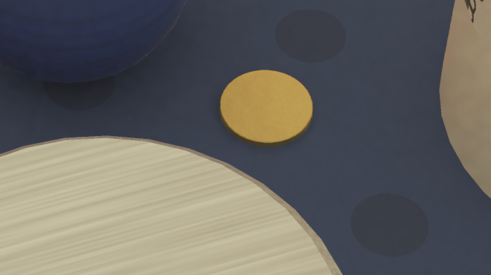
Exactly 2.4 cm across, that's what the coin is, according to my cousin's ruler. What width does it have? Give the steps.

Physical size = 2.4 cm (as stated)
No estimate is needed, so the answer is 2.4 cm.
